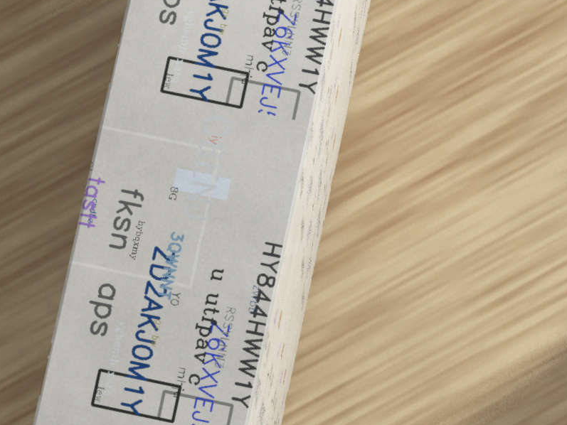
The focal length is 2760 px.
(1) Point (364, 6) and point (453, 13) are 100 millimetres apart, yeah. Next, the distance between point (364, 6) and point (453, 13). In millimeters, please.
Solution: 100
